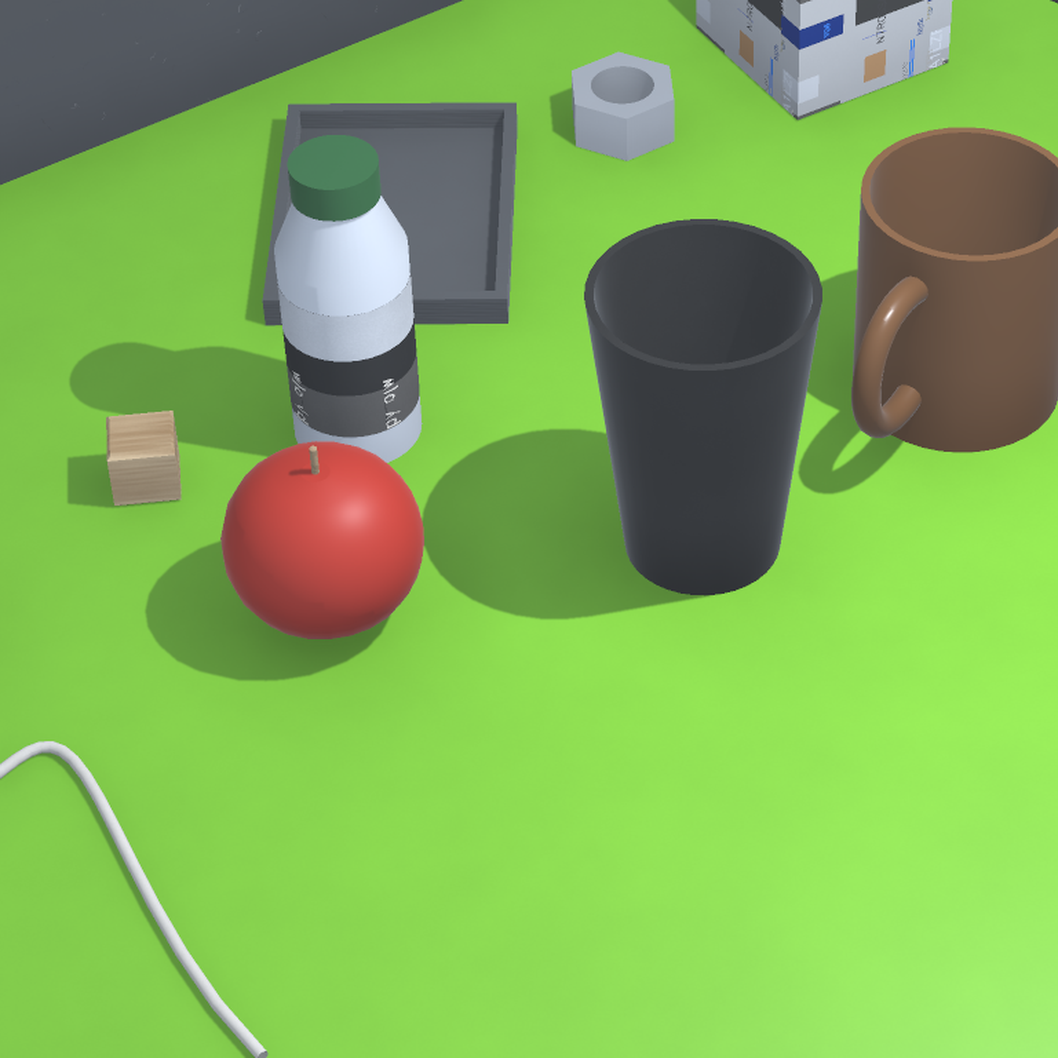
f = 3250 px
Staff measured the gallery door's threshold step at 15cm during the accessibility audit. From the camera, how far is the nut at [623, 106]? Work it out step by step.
True span: about 3.8 cm
Edges: (573, 106), (672, 106)
Span in pixels = 672 - 573 = 99 px
Depth = focal length * true span / span in pixels = 3250 * 3.8 / 99 = 124.7 cm
